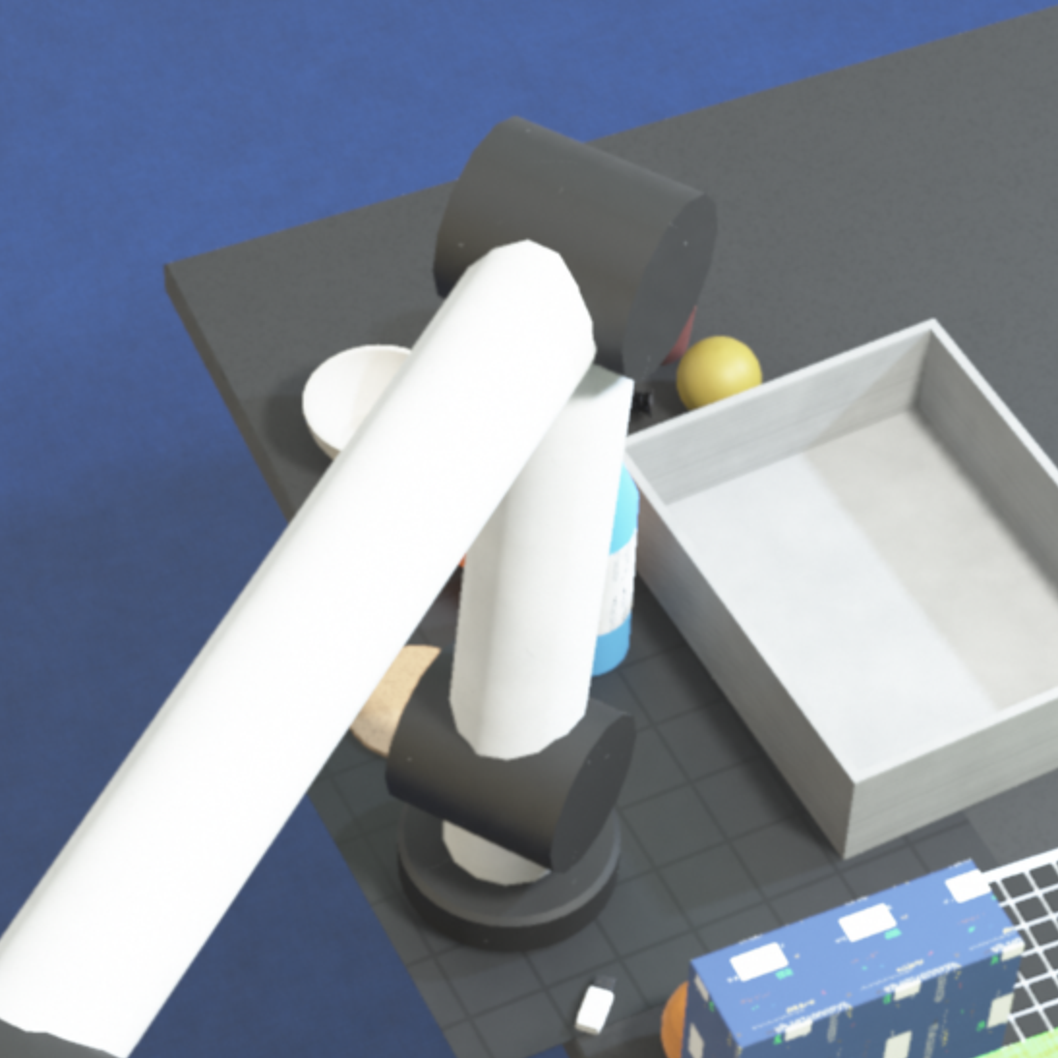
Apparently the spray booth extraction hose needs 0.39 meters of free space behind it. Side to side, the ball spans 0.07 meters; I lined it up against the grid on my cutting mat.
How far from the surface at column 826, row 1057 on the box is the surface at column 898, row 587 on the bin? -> around 0.7 meters
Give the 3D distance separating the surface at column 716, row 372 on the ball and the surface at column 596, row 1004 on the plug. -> around 0.63 meters
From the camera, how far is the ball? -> around 3.27 meters
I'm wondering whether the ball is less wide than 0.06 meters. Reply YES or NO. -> NO
